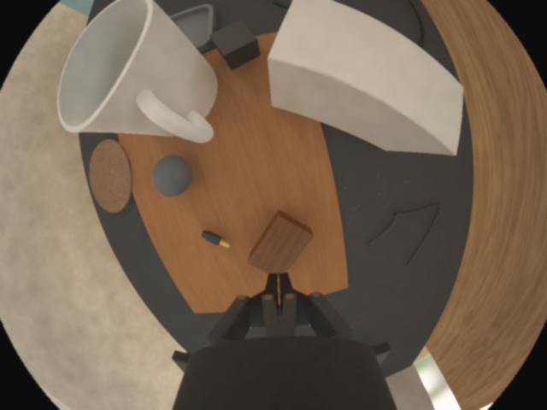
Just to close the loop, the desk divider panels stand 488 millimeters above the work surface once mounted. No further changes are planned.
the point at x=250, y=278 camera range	206 millimeters
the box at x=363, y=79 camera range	66 millimeters
